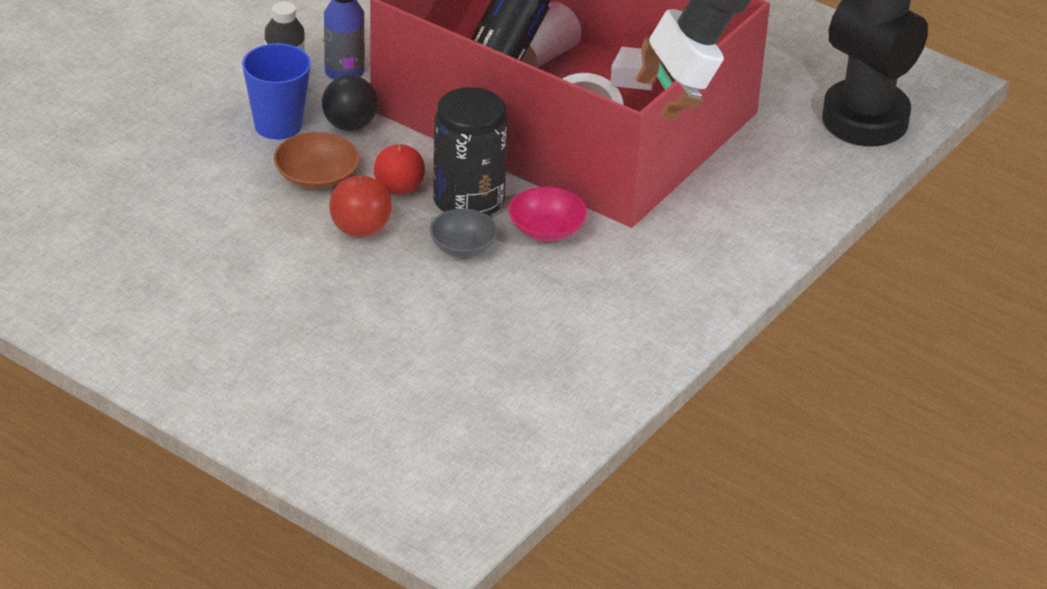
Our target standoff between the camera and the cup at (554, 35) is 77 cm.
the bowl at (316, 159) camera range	331 cm
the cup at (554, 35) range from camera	345 cm
